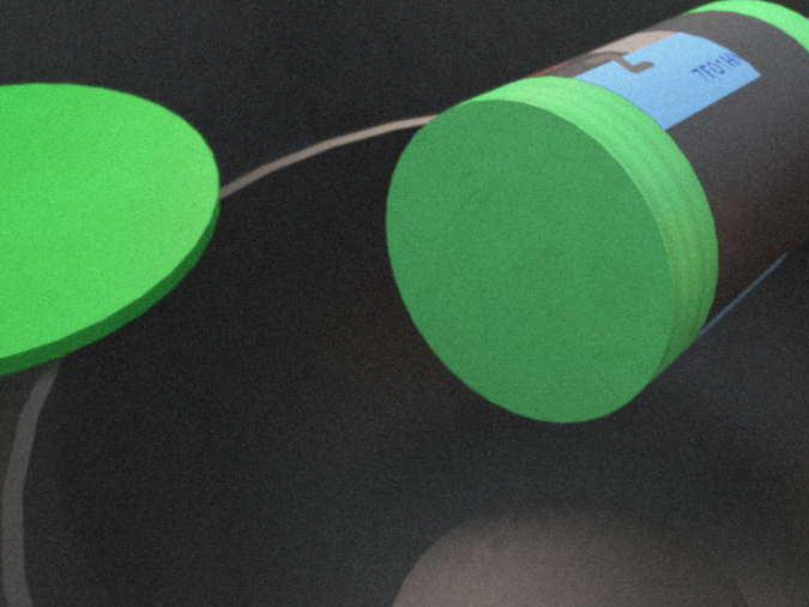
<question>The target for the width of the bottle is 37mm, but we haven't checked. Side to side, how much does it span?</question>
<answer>approximately 48mm</answer>
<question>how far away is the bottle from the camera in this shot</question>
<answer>approximately 158mm</answer>
